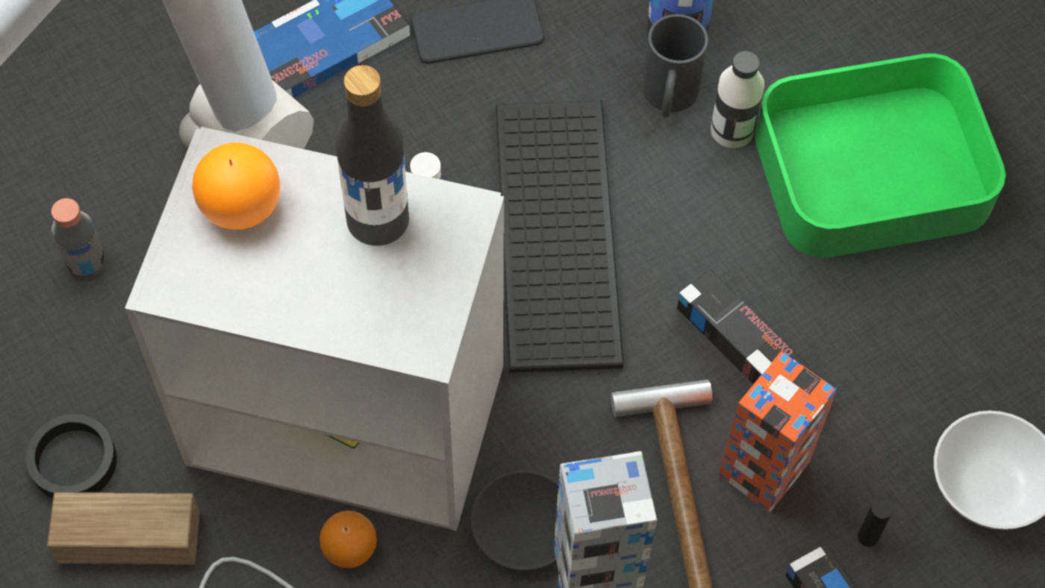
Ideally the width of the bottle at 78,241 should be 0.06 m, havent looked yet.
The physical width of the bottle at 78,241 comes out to 0.04 m.
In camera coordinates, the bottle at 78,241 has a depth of 2.08 m.
